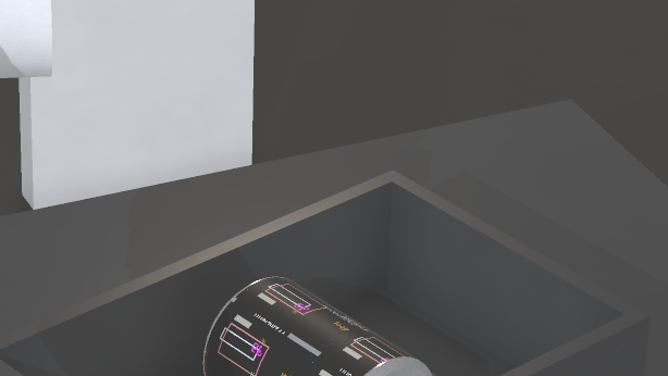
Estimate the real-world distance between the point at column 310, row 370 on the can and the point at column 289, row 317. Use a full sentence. In the real scene, the point at column 310, row 370 on the can and the point at column 289, row 317 are separated by 0.04 m, point to point.
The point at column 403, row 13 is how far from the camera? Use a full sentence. The point at column 403, row 13 has a depth from the camera of 4.07 m.
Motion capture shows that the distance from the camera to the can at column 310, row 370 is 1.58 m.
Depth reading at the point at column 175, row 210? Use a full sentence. The distance between the lens and the point at column 175, row 210 is 1.85 m.
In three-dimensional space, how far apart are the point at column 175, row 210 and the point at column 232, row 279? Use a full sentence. The segment joining the point at column 175, row 210 and the point at column 232, row 279 has a length of 0.18 m.
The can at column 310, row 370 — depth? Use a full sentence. The camera sees the can at column 310, row 370 at a depth of 1.58 m.
